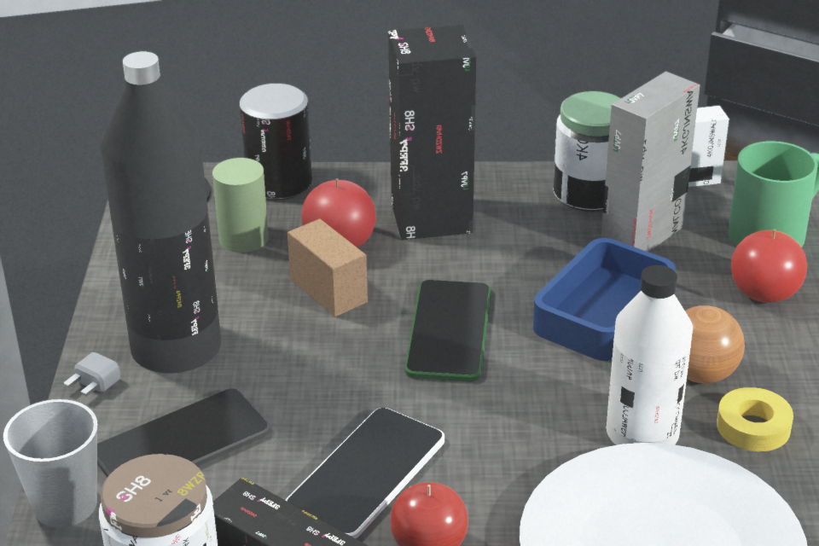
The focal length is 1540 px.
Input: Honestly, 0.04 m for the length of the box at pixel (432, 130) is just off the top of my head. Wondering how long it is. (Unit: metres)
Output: 0.22 m
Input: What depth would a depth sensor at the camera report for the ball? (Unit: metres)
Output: 1.4 m
